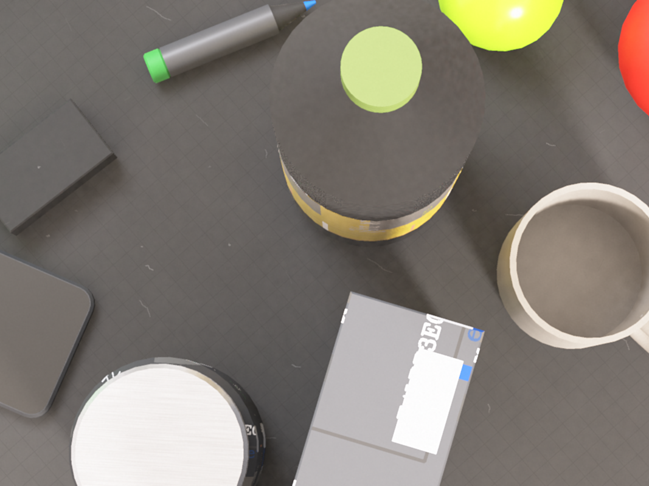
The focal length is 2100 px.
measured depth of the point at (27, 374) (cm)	107
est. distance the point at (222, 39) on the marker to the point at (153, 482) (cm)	25.3
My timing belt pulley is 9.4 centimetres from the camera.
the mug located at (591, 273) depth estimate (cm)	107.6
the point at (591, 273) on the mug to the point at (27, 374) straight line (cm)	29.3
